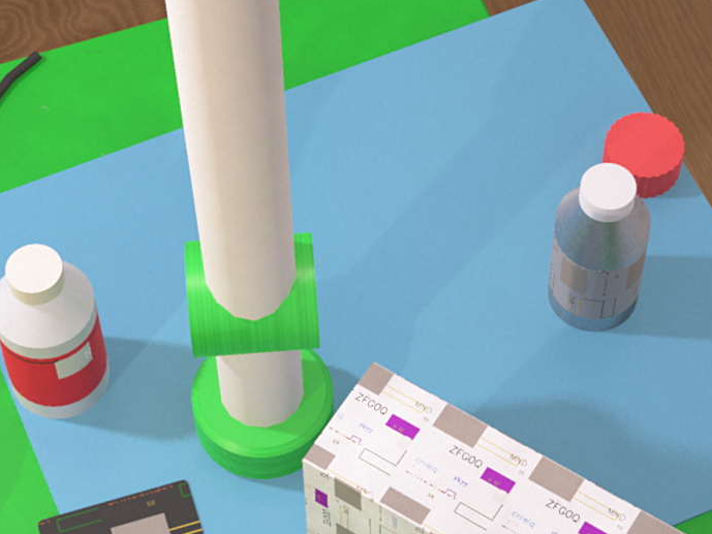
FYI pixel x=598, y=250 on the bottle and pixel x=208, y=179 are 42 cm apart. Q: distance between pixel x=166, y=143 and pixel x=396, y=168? approximately 19 cm
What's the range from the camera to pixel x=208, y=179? approximately 143 cm
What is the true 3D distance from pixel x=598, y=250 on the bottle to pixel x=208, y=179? 42 cm
